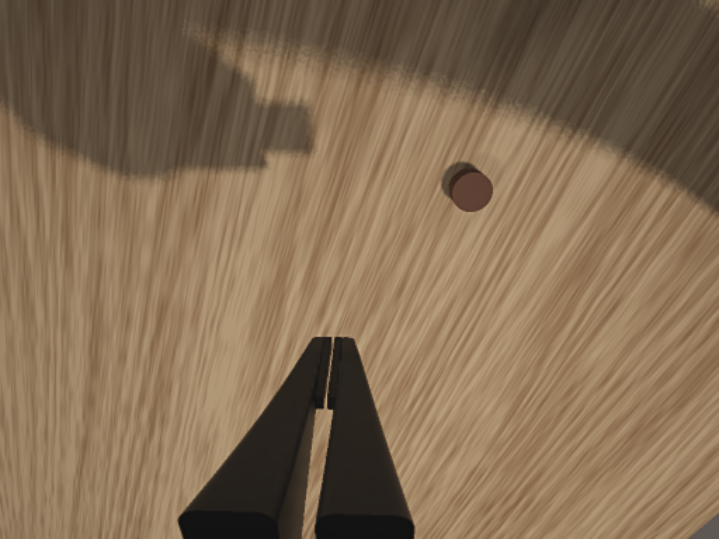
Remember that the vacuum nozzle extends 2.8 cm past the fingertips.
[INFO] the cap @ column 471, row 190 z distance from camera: 20.2 cm.
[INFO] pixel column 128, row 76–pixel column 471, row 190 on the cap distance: 18.3 cm.
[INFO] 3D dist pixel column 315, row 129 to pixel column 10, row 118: 16.2 cm.
